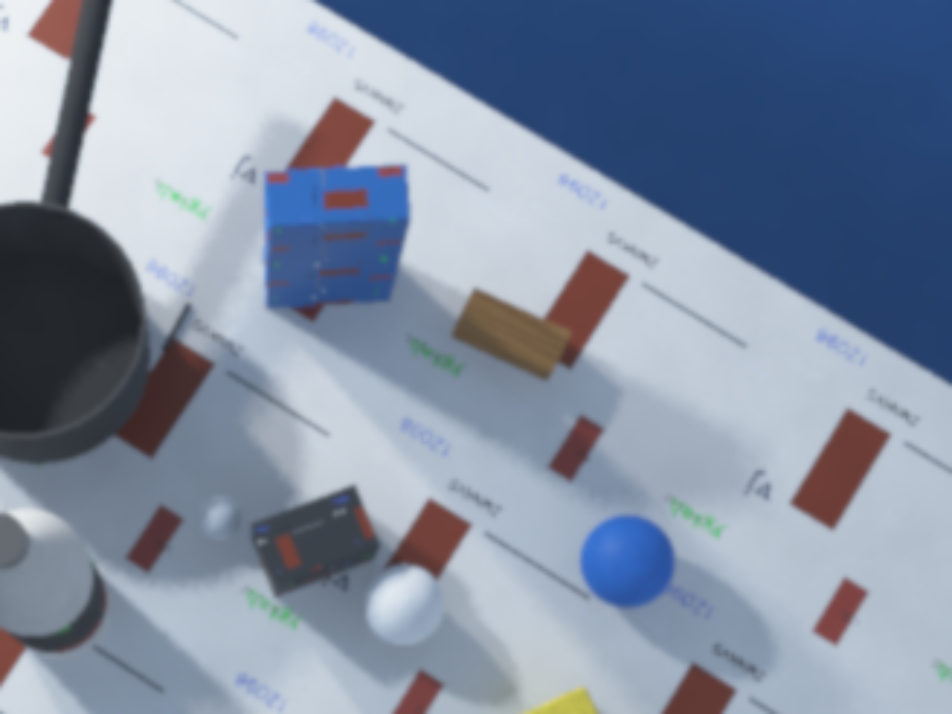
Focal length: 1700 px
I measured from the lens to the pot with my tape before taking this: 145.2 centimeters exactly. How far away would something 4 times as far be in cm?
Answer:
580.8 centimeters
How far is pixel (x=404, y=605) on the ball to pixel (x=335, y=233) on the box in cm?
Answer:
29.6 centimeters
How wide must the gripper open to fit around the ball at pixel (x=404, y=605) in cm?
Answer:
6 centimeters
